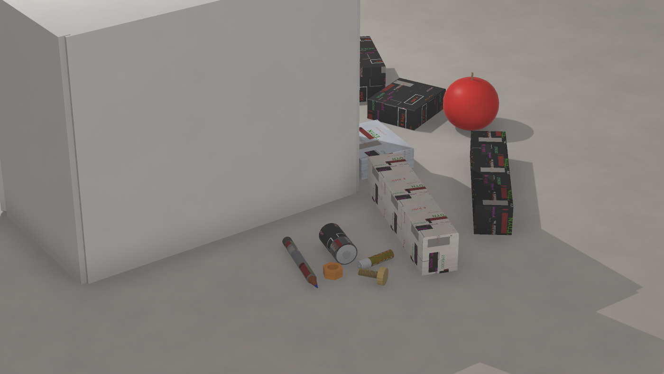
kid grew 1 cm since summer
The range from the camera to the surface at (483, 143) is 178 cm.
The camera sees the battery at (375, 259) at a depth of 159 cm.
